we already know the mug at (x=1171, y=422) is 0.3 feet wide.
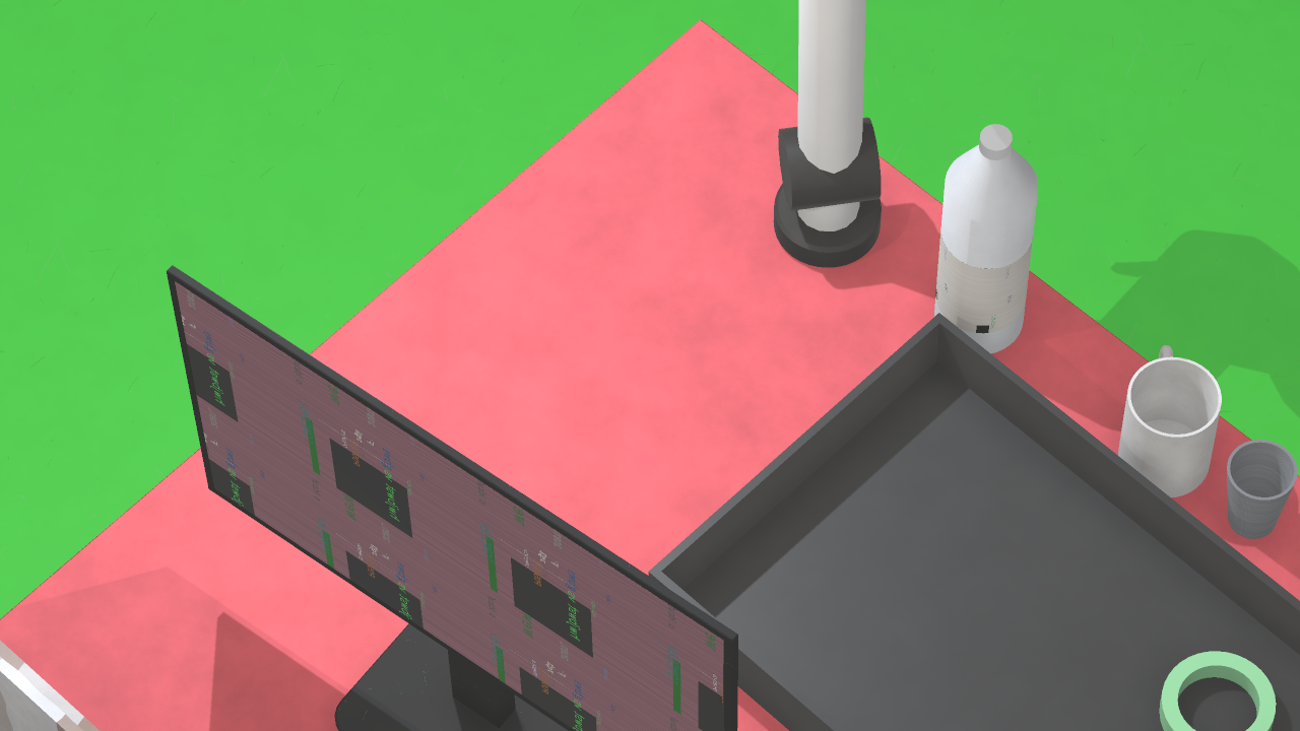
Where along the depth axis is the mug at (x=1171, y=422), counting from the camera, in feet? 14.6 feet
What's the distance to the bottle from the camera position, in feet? 14.1 feet
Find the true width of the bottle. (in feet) 0.3 feet
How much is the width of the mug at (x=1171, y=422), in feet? 0.3 feet
